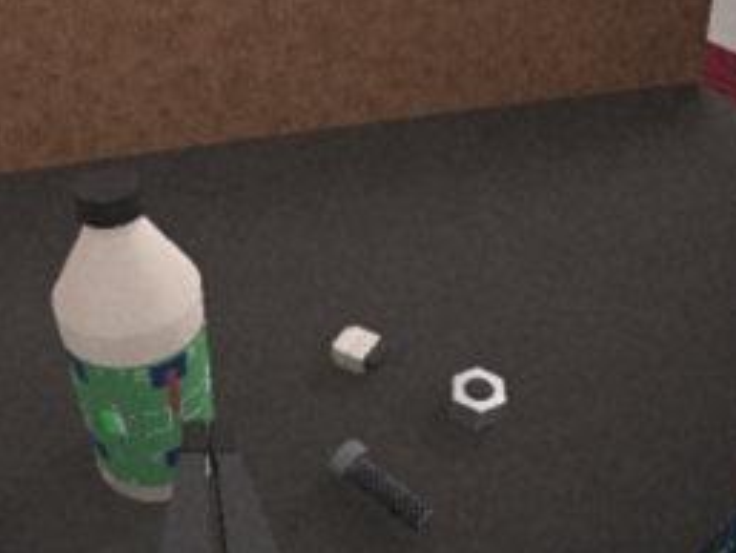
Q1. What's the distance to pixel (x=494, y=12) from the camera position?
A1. Maybe 28.8 inches.

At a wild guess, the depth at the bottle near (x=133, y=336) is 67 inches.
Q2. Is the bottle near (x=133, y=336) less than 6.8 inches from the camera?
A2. no

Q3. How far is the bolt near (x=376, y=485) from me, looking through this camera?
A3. It's 13.1 inches away.

